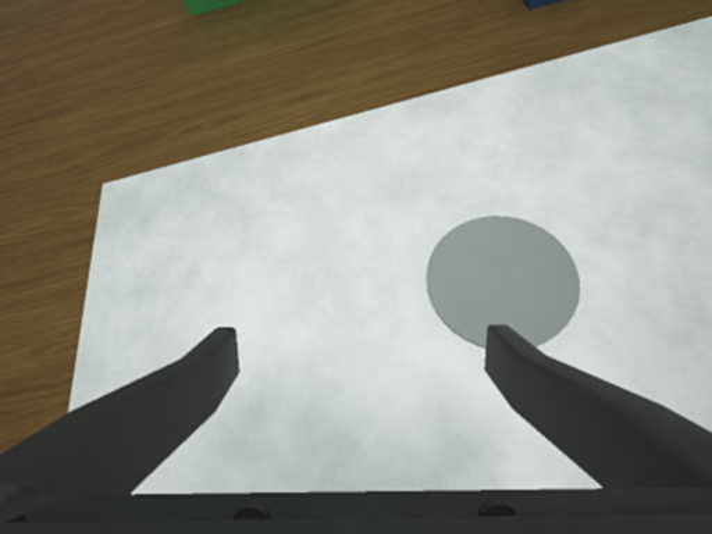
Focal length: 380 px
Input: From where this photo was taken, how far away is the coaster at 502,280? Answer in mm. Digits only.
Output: 255
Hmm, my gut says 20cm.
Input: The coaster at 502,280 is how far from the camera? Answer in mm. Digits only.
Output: 255
